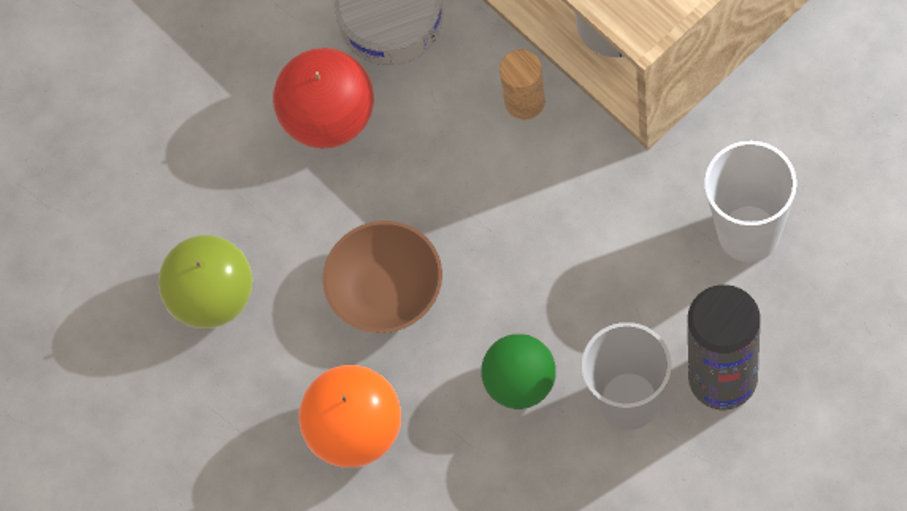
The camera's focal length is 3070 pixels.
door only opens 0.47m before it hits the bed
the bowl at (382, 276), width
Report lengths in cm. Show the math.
Distance from the camera ≈ 236.9 cm
Edges: (322, 276), (441, 276)
Apparent size = 441 - 322 = 119 px
Physical size = distance from the camera * apparent size / focal length = 236.9 * 119 / 3070 = 9.2 cm
